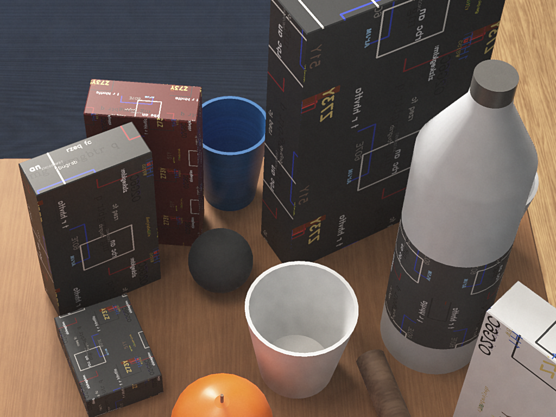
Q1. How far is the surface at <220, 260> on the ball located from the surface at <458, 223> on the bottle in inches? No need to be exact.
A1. approximately 10 inches

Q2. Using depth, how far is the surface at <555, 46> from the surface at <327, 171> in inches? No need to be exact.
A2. approximately 66 inches

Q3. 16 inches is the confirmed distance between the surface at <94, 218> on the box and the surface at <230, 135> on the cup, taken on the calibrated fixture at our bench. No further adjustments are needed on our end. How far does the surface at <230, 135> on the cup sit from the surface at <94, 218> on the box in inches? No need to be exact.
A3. 16 inches

